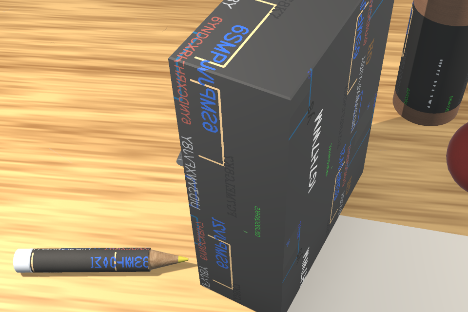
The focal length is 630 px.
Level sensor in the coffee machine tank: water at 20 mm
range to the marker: 434 mm
